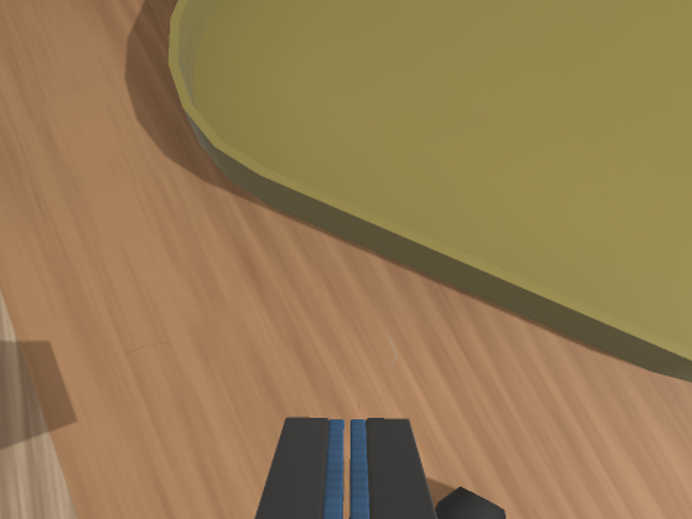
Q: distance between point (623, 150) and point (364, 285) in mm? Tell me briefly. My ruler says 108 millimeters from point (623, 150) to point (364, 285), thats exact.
The answer is 108 millimeters.
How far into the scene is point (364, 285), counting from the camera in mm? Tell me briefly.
Depth: 220 millimeters.
